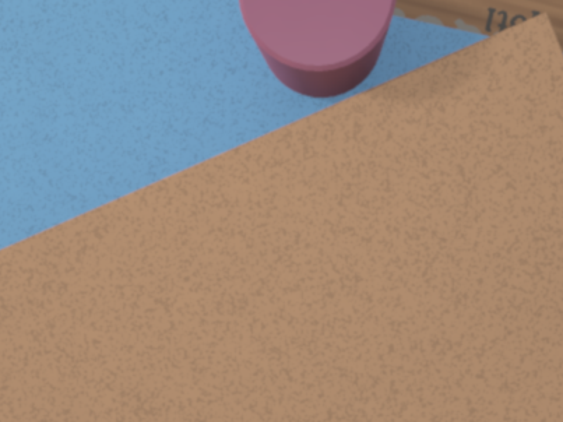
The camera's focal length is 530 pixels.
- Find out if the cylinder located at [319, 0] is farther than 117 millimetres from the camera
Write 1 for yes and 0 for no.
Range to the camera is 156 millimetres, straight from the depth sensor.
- 1.
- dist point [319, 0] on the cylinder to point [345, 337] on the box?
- 106 millimetres.
